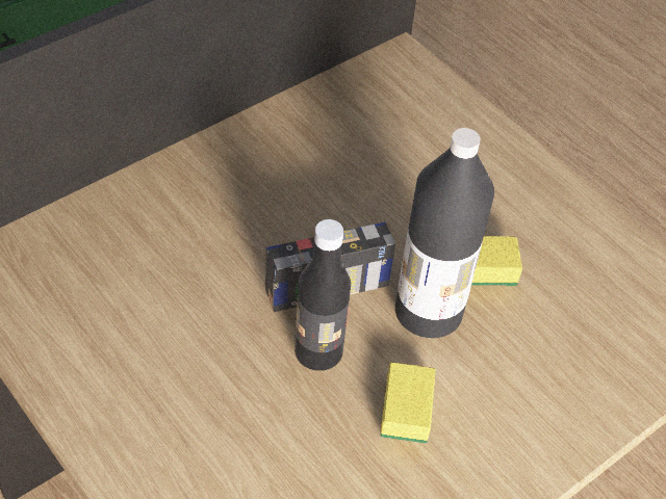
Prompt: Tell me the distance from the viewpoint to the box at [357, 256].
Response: Estimated at 1.35 m.

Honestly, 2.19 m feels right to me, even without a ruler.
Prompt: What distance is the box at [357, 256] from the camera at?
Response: Approximately 1.35 m.

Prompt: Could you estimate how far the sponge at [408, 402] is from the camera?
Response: 1.28 m or so.

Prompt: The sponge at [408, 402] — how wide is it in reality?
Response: Something like 0.06 m.

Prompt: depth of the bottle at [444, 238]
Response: Around 1.23 m.

